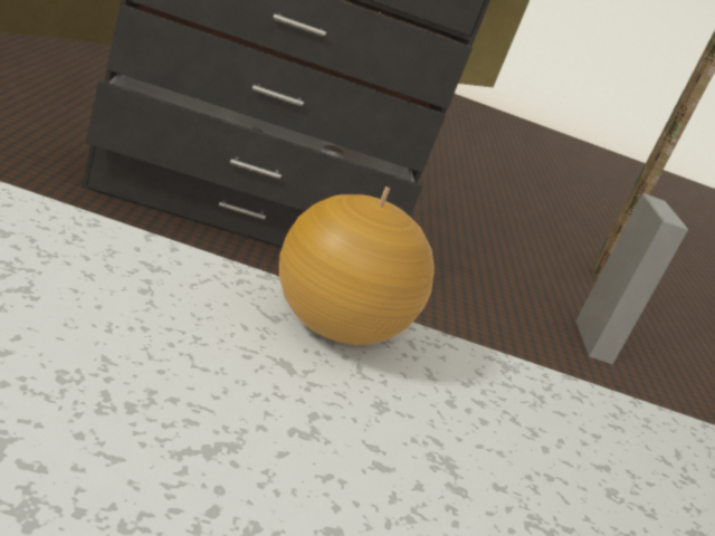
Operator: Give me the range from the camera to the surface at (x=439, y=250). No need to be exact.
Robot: around 244 cm
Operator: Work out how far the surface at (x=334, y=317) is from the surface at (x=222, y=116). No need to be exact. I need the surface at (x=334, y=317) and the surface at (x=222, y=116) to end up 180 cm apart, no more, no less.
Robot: around 173 cm
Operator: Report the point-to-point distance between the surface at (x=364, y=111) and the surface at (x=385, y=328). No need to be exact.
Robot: around 149 cm
